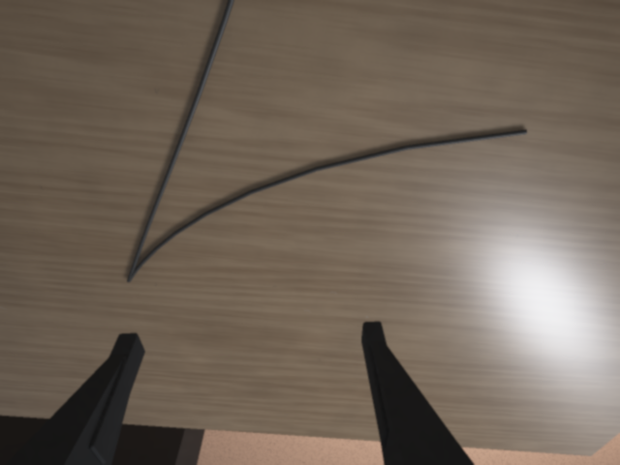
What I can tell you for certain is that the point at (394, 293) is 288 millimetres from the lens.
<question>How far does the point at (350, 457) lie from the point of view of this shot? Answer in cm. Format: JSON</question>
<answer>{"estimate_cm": 198.9}</answer>
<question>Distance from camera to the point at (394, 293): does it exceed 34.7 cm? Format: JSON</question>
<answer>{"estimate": false}</answer>
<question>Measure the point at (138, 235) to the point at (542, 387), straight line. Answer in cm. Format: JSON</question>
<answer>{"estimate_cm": 38}</answer>
